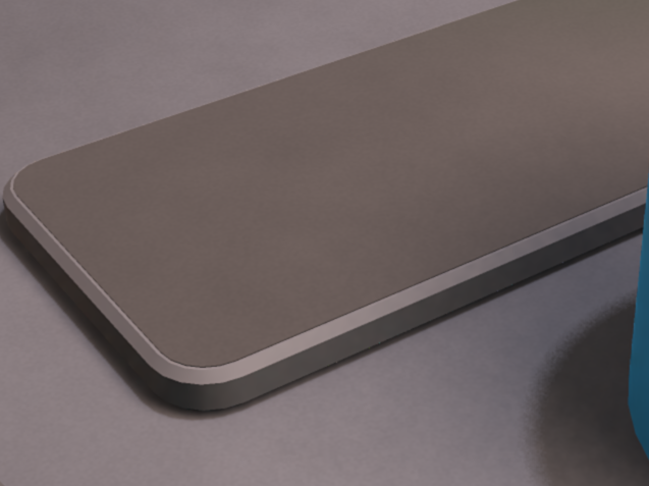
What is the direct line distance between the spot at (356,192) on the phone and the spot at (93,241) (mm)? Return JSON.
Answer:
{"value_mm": 45}
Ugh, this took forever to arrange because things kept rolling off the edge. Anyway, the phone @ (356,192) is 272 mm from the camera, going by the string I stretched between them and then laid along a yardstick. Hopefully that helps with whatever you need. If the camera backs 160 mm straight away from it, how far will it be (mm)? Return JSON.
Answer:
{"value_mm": 432}
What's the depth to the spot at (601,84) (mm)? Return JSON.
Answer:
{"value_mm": 299}
